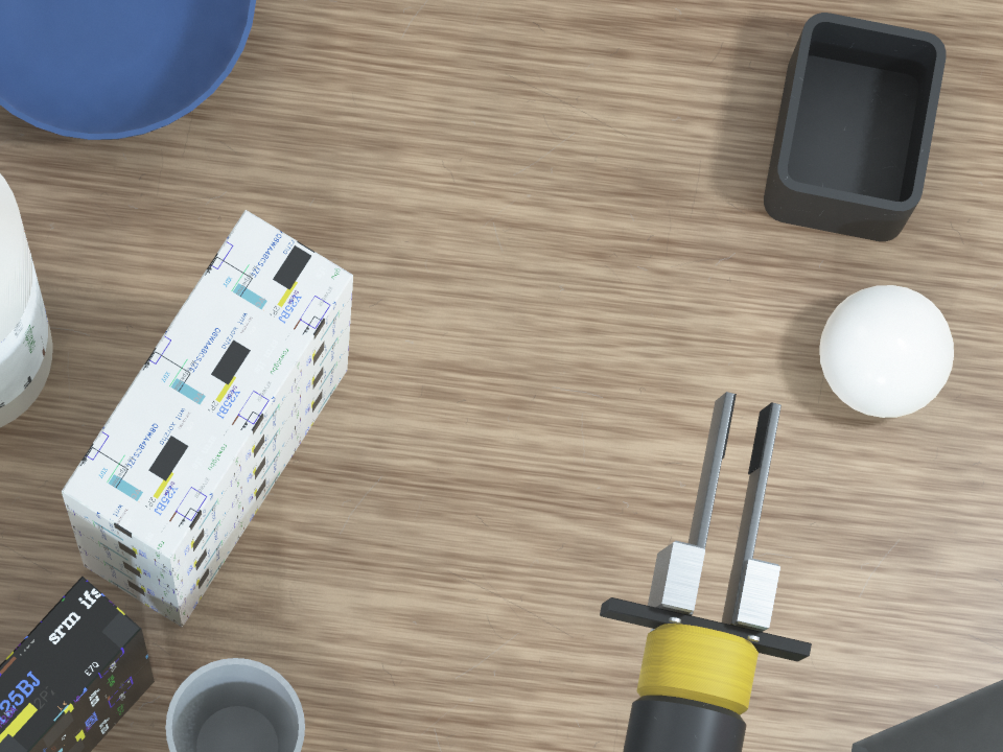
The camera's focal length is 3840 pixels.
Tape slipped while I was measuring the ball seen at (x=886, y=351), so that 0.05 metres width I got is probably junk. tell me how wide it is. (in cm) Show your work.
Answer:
Distance ≈ 191.0 cm
Edge pixels: (839, 304), (933, 397)
Span in the image = sqrt((933 - 839)^2 + (397 - 304)^2) = 132 px
Physical span = distance * span in the image / focal length = 191.0 * 132 / 3840 = 6.6 cm
